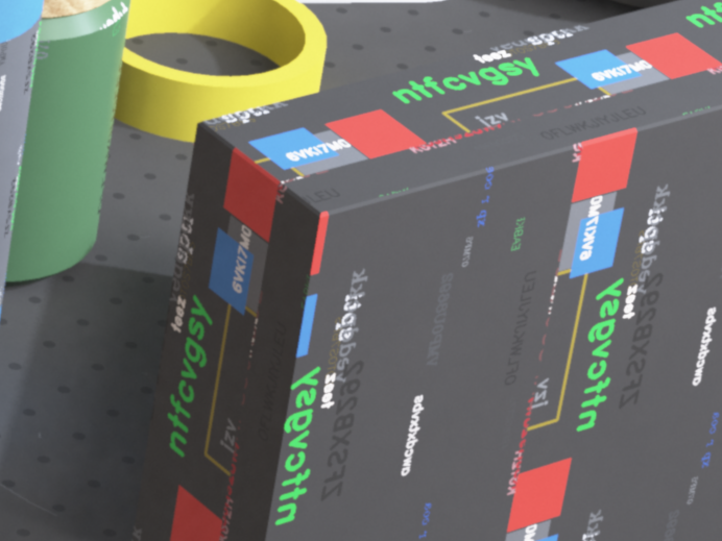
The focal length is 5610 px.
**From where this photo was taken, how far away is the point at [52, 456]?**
1.84 m.

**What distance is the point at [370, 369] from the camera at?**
1.5 m.

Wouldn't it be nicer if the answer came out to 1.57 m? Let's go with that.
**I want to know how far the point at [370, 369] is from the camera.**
1.5 m.

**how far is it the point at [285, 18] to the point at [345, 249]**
0.63 m.

